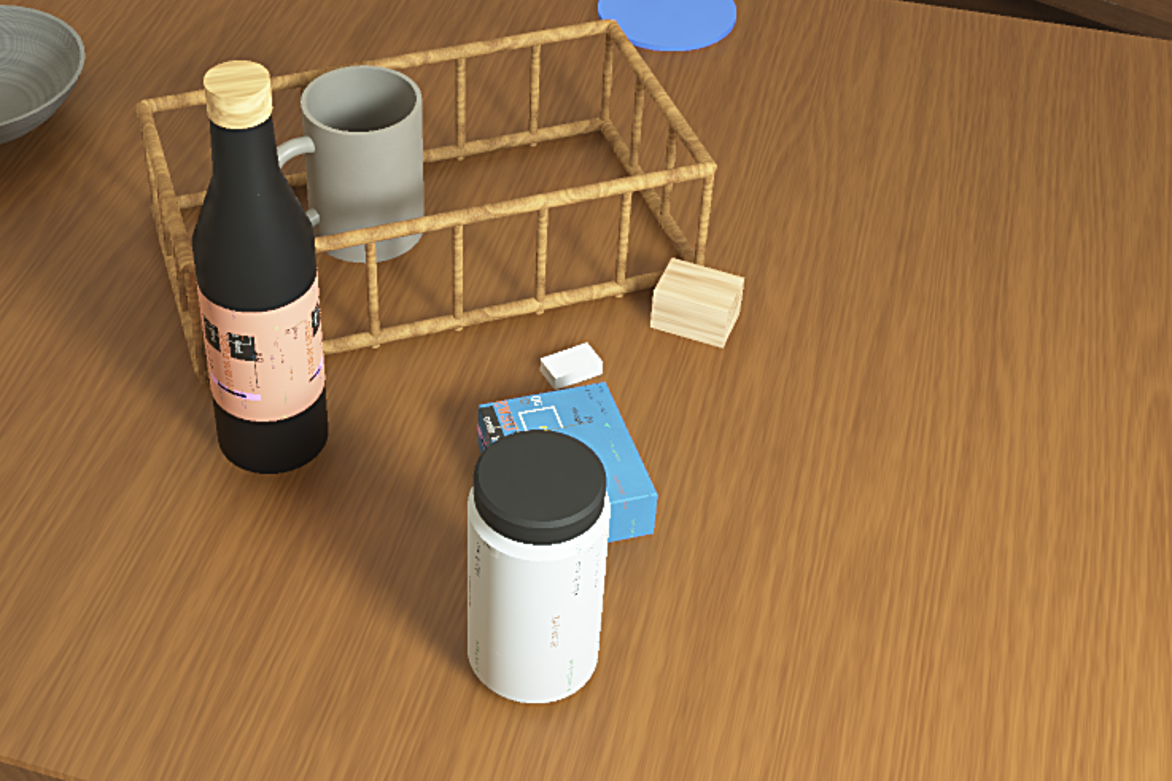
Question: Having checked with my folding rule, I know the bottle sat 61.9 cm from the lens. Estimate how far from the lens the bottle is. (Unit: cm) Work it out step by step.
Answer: Distance from the camera = 61.9 cm (given)
No estimate is needed, so the answer is 61.9 cm.
